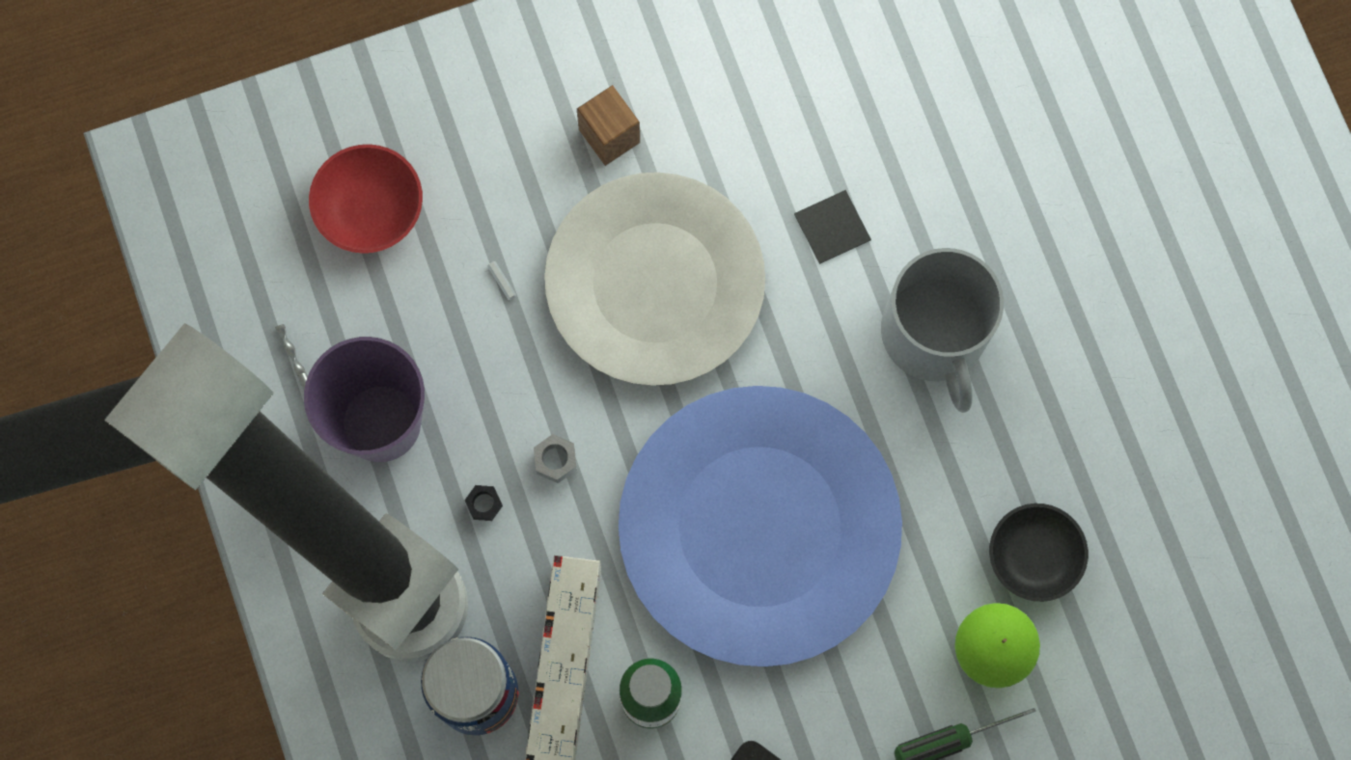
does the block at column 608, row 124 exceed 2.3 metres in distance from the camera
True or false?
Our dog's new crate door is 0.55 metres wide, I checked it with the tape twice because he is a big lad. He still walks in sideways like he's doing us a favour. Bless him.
false
